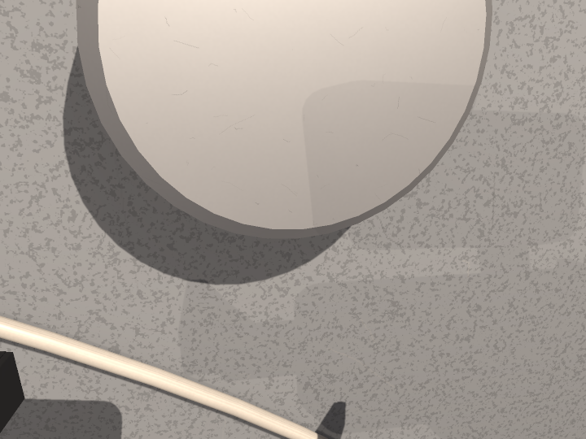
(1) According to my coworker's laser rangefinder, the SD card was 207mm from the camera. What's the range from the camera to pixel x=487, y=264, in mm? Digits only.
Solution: 178
